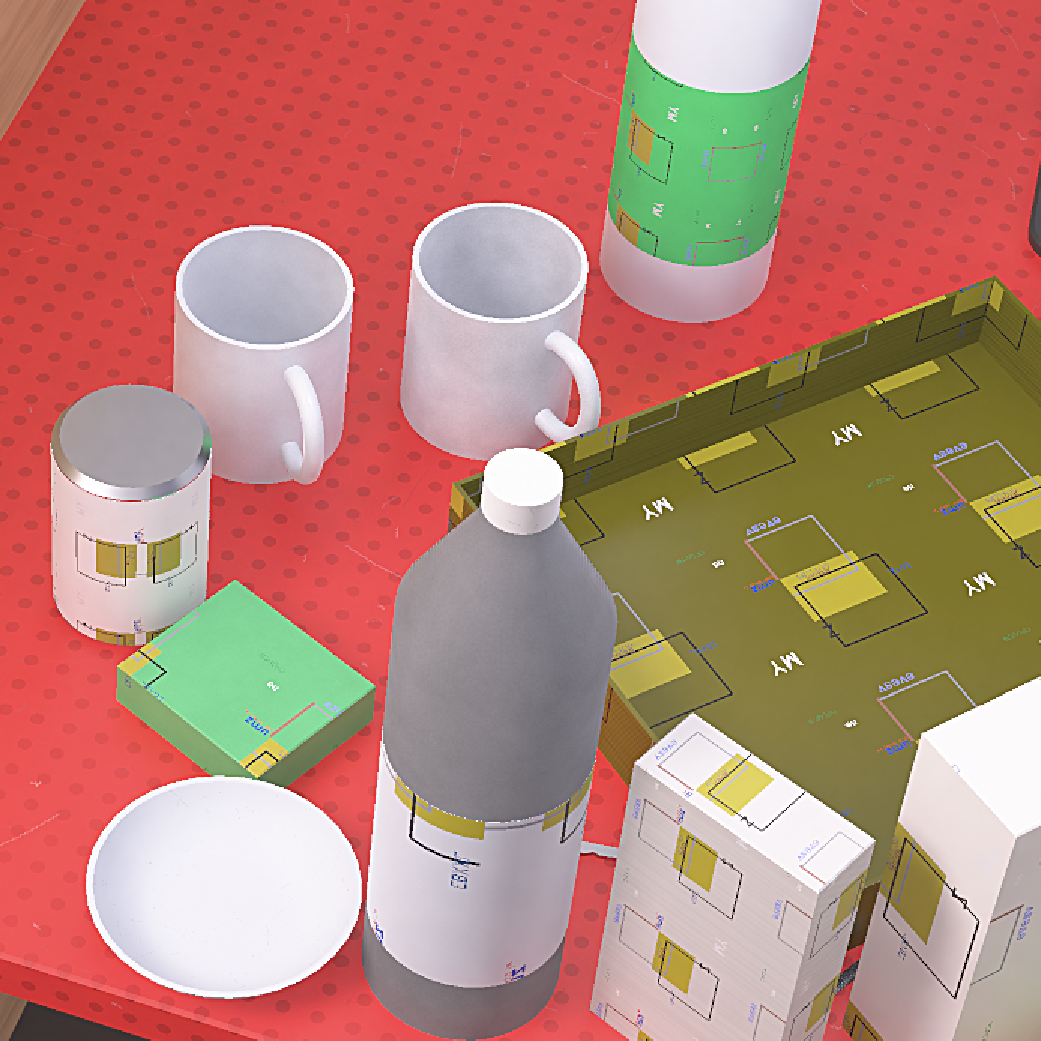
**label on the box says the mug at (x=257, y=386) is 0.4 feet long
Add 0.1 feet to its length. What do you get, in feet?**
0.5

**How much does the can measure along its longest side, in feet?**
0.4

